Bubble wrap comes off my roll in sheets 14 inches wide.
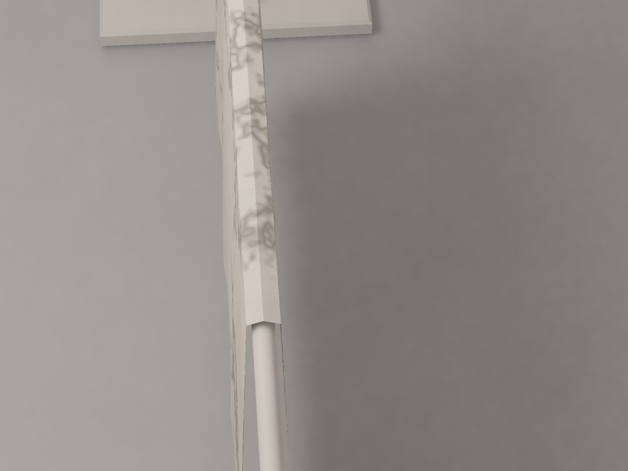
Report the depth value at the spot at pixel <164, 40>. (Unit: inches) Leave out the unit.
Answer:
43
